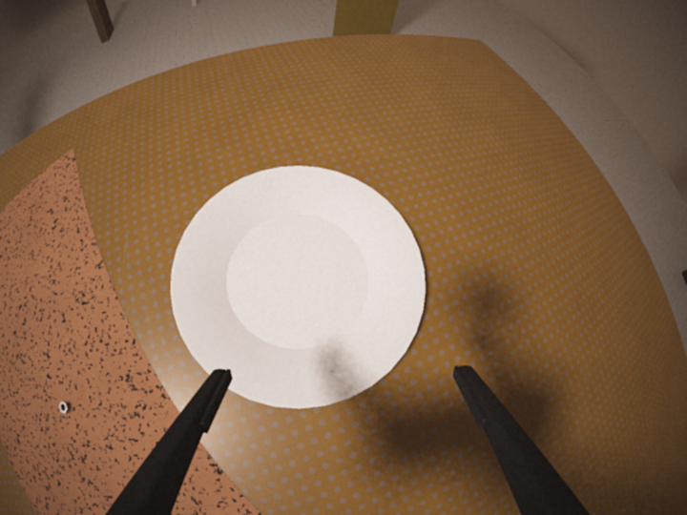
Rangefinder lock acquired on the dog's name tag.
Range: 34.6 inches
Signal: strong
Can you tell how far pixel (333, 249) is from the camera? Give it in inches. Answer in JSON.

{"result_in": 9.9}

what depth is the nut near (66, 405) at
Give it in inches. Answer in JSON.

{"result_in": 6.4}

